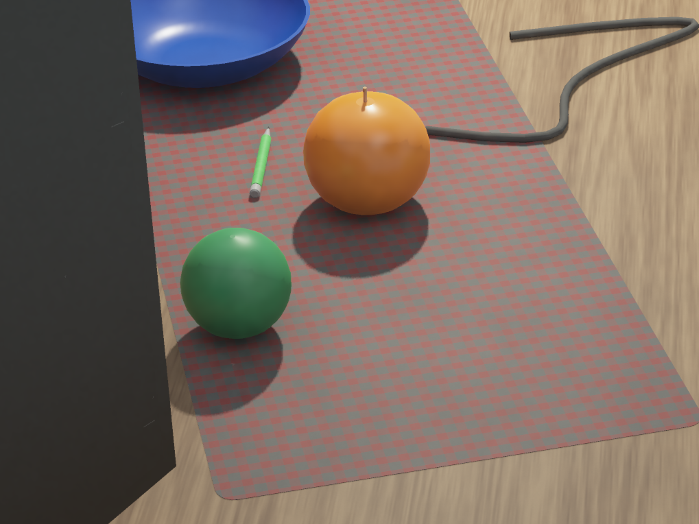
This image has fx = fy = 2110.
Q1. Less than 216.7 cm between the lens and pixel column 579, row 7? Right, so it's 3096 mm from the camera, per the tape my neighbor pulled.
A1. No.

